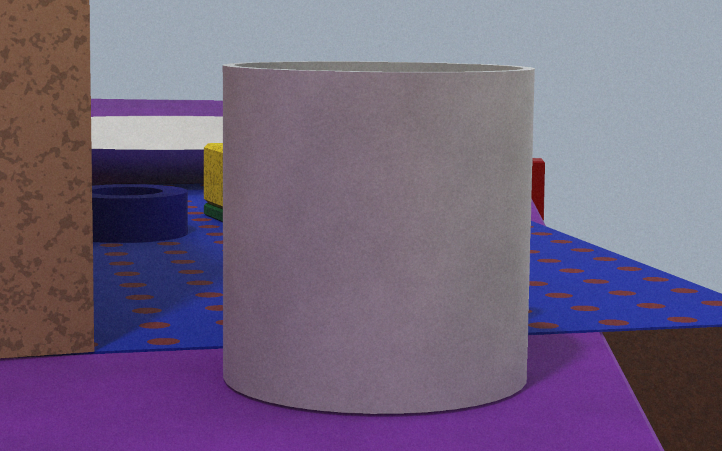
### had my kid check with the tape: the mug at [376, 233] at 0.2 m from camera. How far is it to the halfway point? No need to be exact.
Going by the figure you gave, it's 0.1 m.

